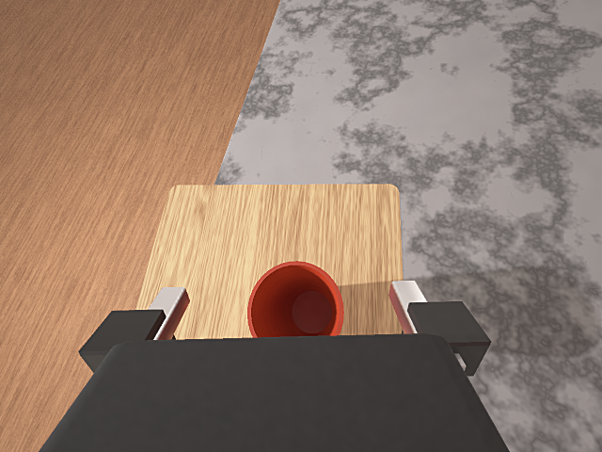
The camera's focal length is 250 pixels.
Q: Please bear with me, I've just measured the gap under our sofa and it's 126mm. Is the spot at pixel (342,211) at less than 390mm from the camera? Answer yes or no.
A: yes
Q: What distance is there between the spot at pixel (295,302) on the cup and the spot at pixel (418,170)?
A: approximately 218mm
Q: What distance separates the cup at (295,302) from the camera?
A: approximately 281mm
